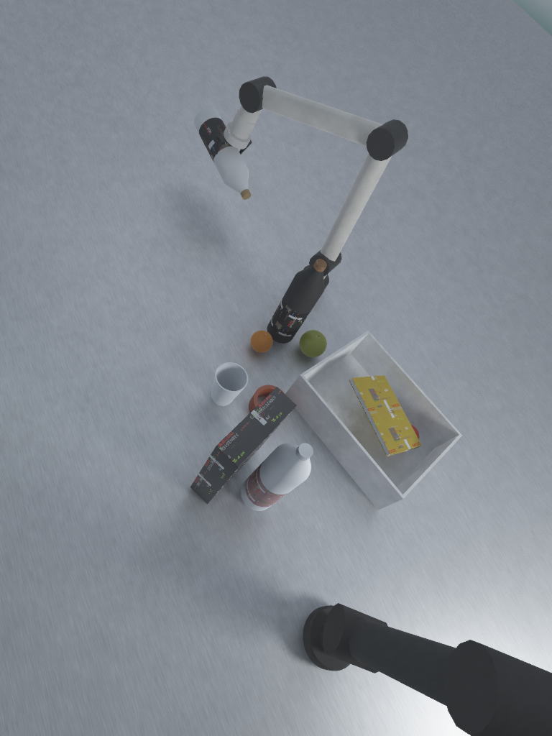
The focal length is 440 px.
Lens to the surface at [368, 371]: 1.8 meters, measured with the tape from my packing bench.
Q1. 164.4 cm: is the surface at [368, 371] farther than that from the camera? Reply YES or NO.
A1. YES

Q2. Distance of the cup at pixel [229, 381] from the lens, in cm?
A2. approx. 152.6 cm

